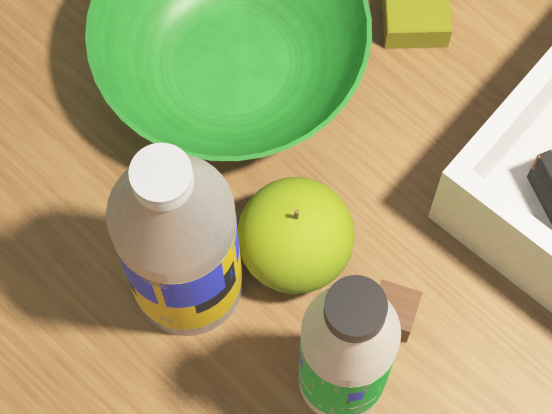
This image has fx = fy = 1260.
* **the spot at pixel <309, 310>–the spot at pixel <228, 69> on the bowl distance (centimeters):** 23
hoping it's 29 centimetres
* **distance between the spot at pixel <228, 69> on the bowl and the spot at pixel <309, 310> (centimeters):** 23
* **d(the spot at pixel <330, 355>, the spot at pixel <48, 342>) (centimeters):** 21
